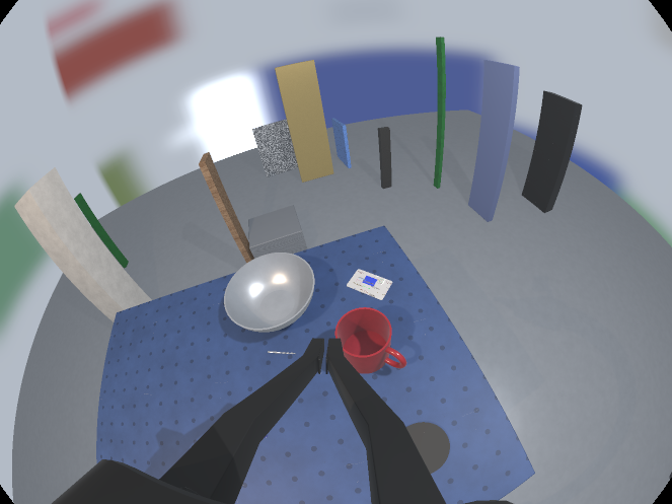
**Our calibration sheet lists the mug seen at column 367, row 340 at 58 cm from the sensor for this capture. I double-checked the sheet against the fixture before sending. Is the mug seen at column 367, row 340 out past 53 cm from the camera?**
yes

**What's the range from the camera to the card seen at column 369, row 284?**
70.5 cm

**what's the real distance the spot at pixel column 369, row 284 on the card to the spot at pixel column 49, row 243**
235.1 cm

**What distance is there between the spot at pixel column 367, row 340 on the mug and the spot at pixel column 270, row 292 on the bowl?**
32.3 cm

